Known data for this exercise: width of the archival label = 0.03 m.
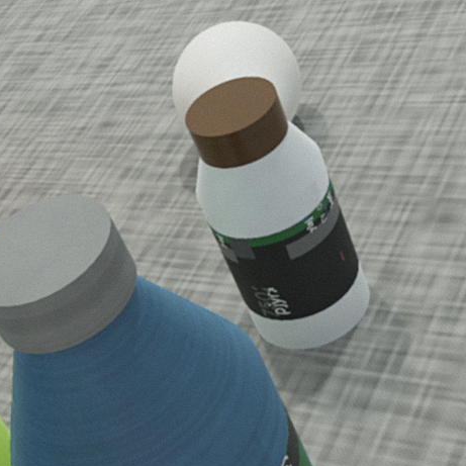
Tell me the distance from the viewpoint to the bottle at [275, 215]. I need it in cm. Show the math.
Real span ≈ 4.1 cm
Edges: (215, 236), (333, 189)
Span in pixels = √((333 − 215)² + (236 − 189)²) = 127 px
Focal length ≈ 1080 px
Distance = focal length × real span ÷ span in pixels = 1080 × 4.1 ÷ 127 = 34.9 cm
